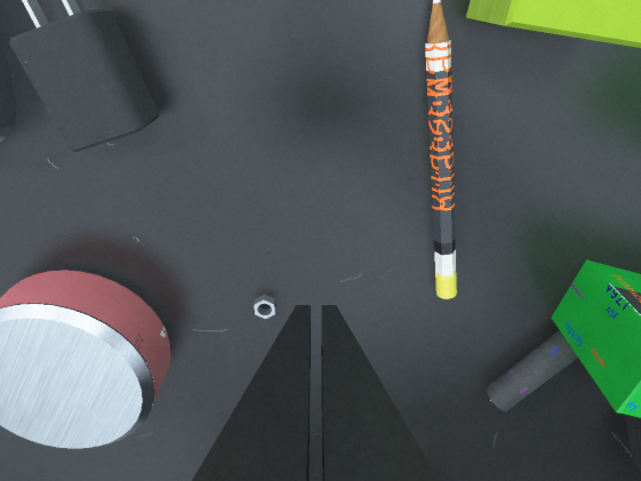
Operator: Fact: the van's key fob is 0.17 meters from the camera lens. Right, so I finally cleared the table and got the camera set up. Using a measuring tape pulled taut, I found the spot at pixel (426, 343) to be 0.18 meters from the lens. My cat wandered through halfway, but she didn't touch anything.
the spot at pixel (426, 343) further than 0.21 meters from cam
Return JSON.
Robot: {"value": false}
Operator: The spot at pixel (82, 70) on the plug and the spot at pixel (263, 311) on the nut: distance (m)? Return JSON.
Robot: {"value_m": 0.09}
